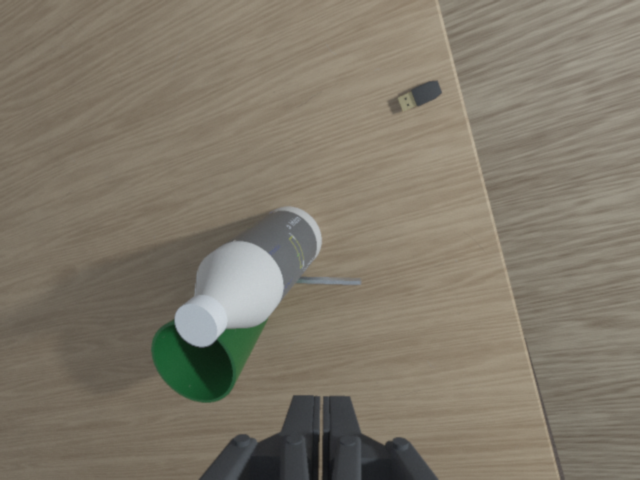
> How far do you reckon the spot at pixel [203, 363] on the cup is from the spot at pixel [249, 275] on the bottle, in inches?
7 inches
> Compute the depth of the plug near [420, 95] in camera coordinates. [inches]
13.5 inches
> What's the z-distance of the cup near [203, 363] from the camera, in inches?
16.9 inches
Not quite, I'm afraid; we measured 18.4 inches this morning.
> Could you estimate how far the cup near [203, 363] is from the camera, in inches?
18.4 inches
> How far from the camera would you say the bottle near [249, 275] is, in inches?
12.7 inches
